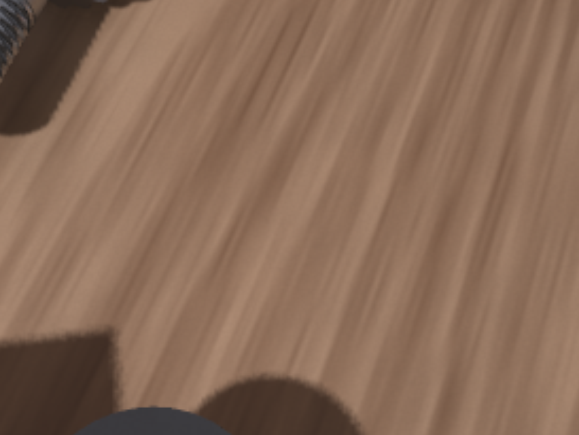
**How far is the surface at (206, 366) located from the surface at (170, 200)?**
It comes to 3.8 cm.

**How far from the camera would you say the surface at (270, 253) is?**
Estimated at 20.3 cm.

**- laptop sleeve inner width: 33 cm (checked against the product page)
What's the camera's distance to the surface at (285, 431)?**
I'd say 18.4 cm.

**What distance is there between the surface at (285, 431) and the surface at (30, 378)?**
Straight line: 4.9 cm.

